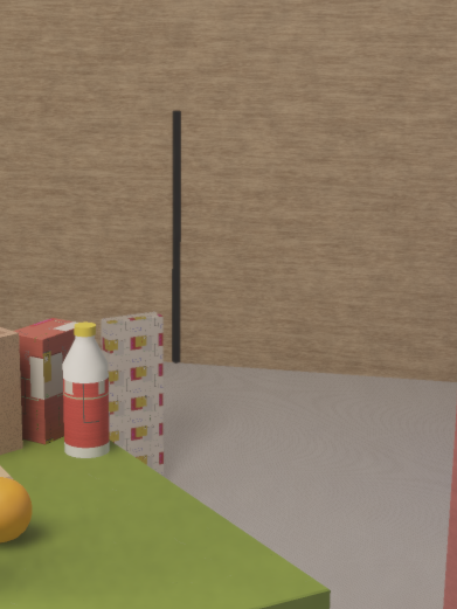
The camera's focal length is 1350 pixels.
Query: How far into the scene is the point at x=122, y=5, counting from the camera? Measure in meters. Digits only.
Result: 5.01
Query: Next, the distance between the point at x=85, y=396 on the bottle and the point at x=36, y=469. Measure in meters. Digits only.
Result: 0.12
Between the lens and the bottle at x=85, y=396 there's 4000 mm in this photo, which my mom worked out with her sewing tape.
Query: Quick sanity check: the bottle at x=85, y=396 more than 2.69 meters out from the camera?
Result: yes
